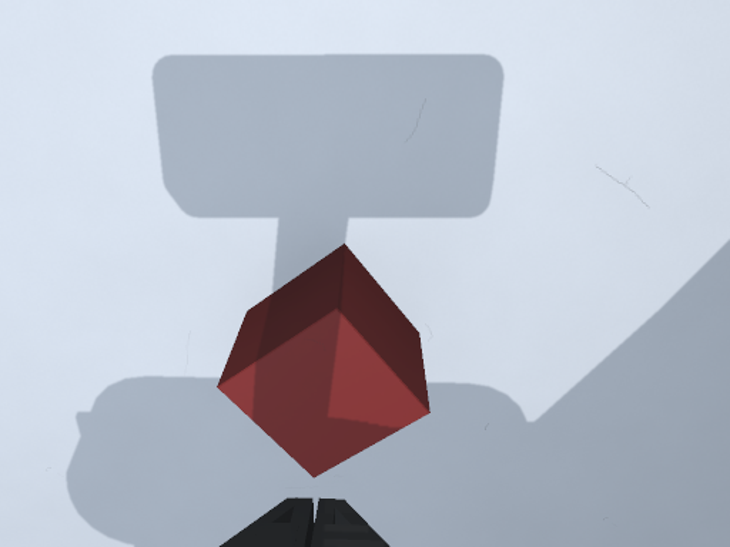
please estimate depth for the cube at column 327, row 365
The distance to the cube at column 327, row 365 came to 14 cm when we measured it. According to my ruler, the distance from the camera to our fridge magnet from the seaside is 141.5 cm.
14 cm
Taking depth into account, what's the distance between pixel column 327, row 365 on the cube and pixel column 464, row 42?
8.8 cm
